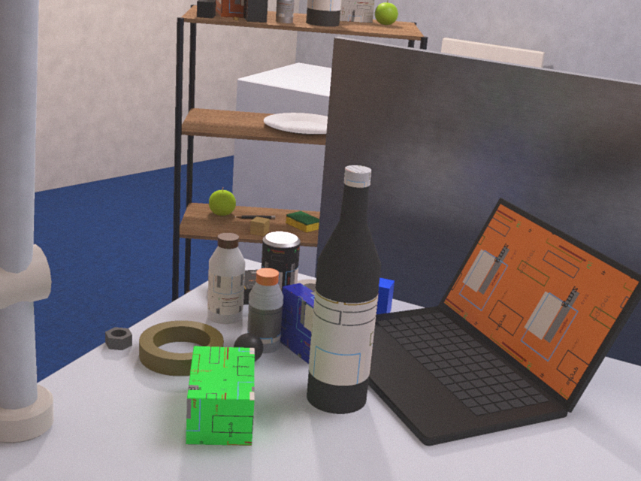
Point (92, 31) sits 4400 mm from the camera.
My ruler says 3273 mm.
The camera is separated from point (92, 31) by 3273 mm.
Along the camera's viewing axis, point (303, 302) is 882 mm out.
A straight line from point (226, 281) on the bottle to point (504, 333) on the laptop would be 296 mm long.
